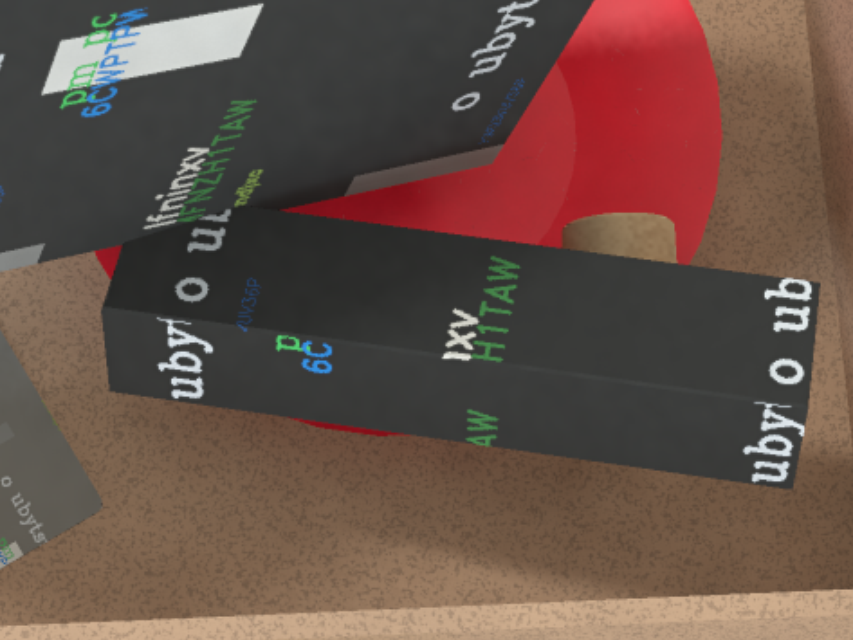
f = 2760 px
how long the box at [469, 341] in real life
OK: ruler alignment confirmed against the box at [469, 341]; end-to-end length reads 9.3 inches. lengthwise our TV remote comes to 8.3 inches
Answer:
9.3 inches end to end.
